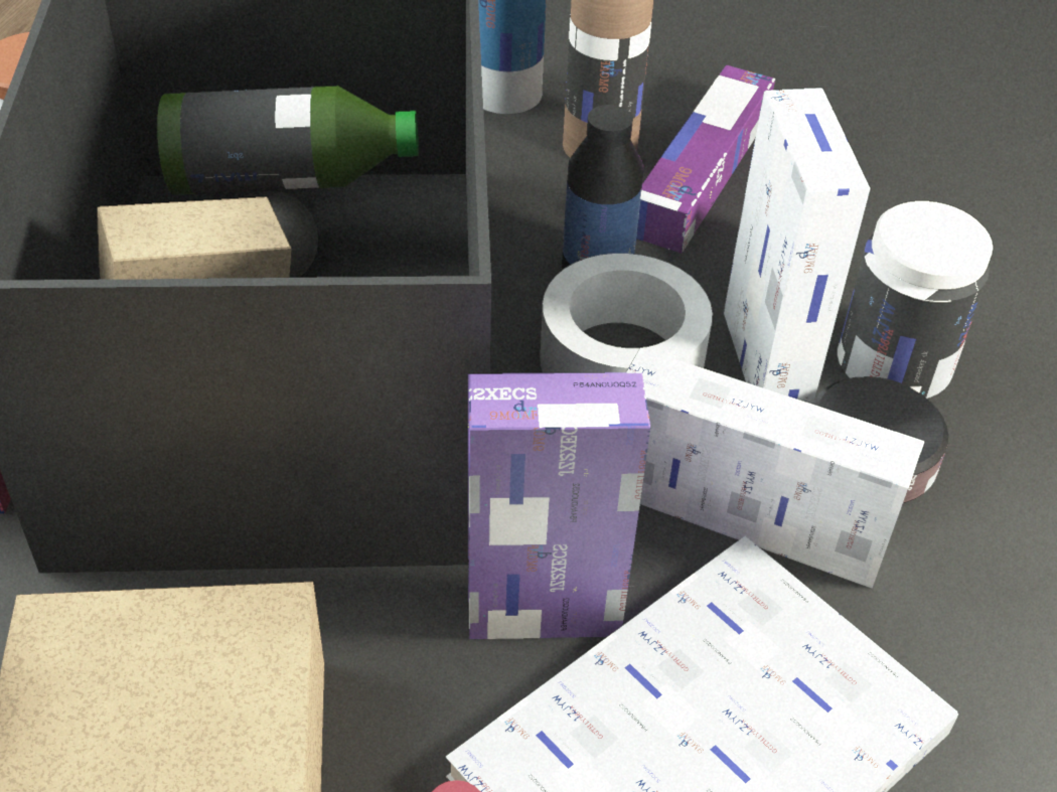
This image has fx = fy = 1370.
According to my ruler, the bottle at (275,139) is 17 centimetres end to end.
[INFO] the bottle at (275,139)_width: 7 centimetres
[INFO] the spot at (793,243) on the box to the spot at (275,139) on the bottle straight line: 35 centimetres
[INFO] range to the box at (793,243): 79 centimetres
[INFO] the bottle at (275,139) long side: 17 centimetres
